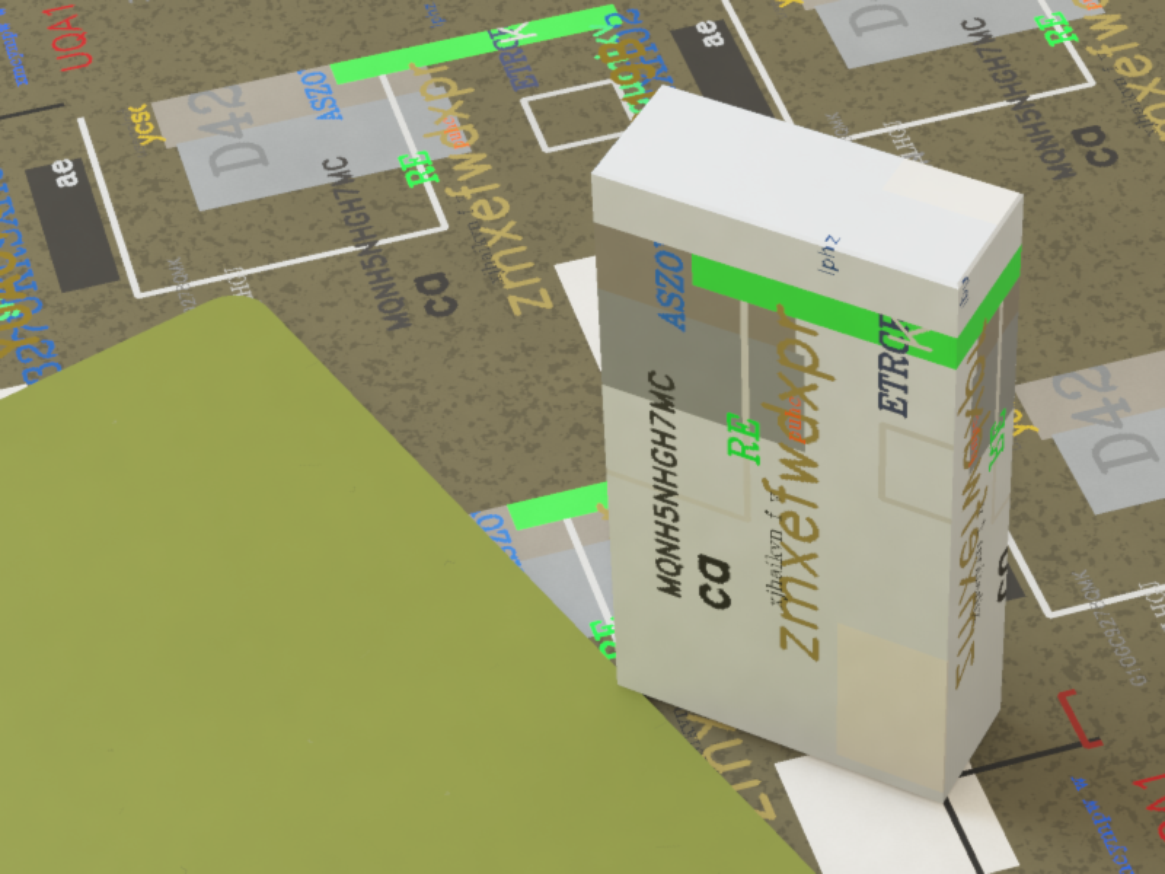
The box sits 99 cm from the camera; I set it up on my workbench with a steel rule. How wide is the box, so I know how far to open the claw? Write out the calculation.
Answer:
Depth ≈ 99.0 cm (as stated)
Edges: (604, 434), (1010, 453)
Span in the image = sqrt((1010 - 604)^2 + (453 - 434)^2) = 406 px
Focal length ≈ 4060 px
True span = depth * span in the image / focal length = 99.0 * 406 / 4060 = 9.9 cm
